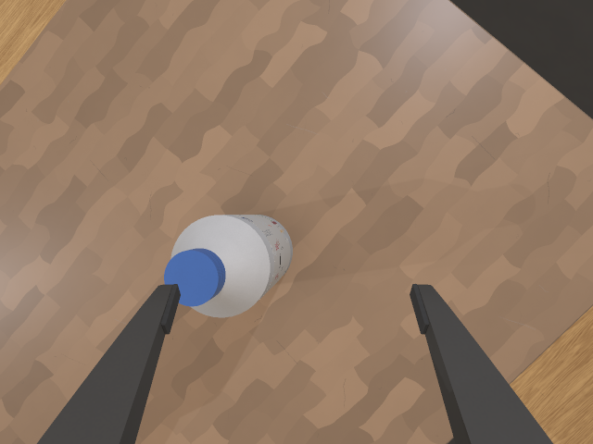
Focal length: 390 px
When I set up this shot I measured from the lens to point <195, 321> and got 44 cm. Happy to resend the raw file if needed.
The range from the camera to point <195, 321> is 44 cm.
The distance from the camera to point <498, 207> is 39.7 cm.
